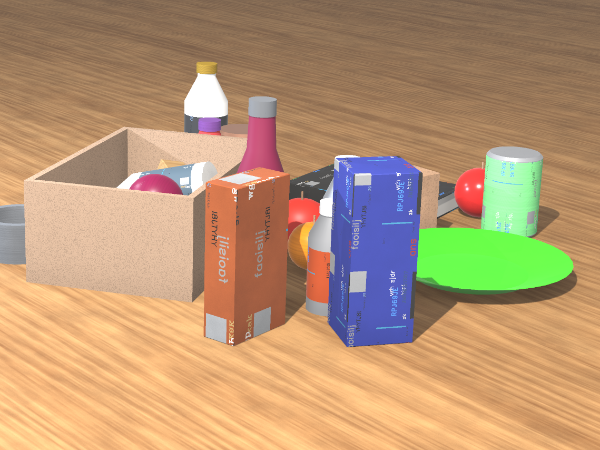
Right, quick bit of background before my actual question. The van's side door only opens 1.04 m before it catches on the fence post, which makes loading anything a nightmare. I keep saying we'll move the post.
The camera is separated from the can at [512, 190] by 1.72 m.
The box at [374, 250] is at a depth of 1.33 m.
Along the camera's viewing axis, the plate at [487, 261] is 1.63 m out.
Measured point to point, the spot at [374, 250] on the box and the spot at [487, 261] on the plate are 0.34 m apart.
